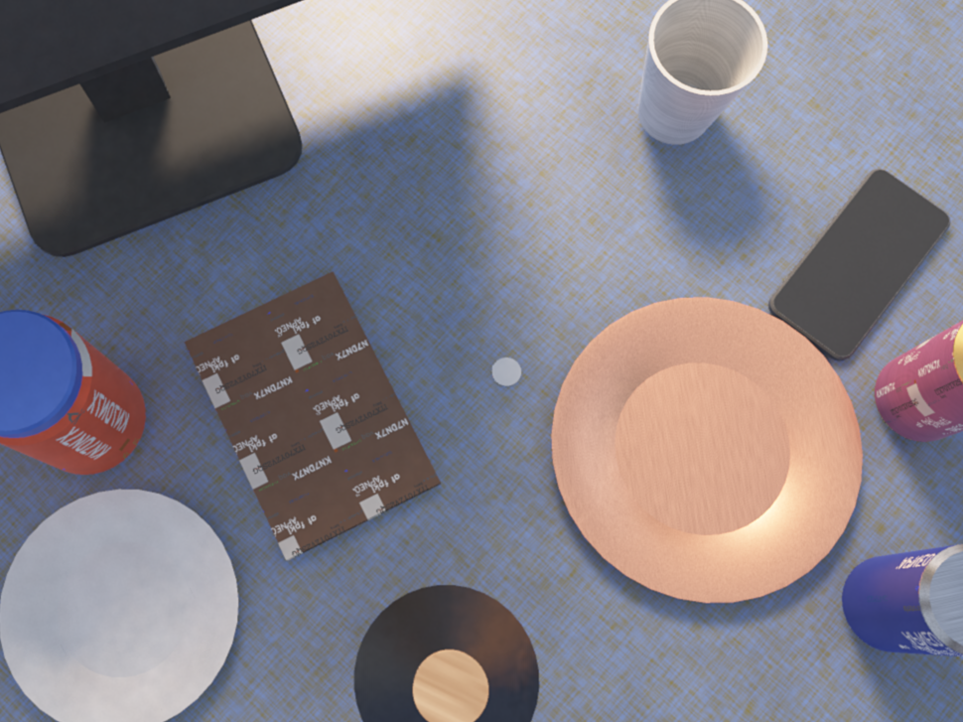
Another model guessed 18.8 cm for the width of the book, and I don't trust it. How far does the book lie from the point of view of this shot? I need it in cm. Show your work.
Actual span ≈ 12.1 cm
Edges: (236, 451), (385, 376)
Span in the image = √((385 - 236)² + (451 - 376)²) = 167 px
Focal length ≈ 1010 px
Distance from the camera = focal length × actual span / span in the image = 1010 × 12.1 / 167 = 73.2 cm
